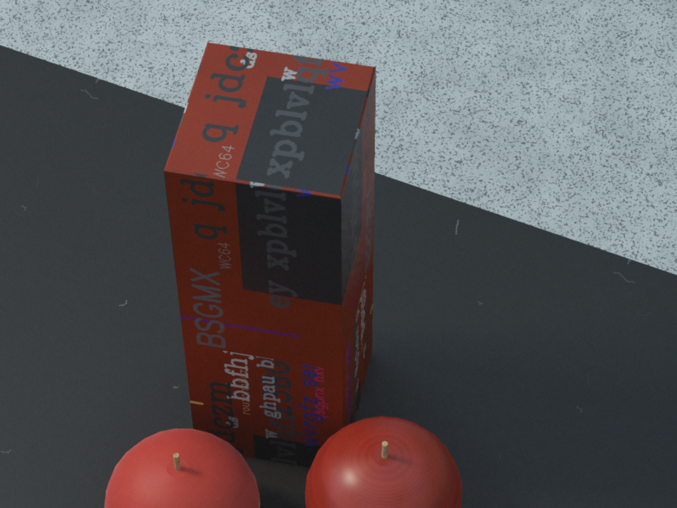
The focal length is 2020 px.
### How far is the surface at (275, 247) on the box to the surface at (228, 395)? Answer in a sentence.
The 3D distance between the surface at (275, 247) on the box and the surface at (228, 395) comes to 4.6 inches.

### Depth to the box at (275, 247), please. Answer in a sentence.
In camera coordinates, the box at (275, 247) has a depth of 31.8 inches.

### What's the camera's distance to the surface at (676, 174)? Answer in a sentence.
The z-distance from the camera to the surface at (676, 174) is 74 inches.

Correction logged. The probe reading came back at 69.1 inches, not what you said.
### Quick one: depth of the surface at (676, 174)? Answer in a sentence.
The z-distance from the camera to the surface at (676, 174) is 69.1 inches.

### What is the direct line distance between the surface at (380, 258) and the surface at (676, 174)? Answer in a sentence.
The straight-line distance between the surface at (380, 258) and the surface at (676, 174) is 33.8 inches.

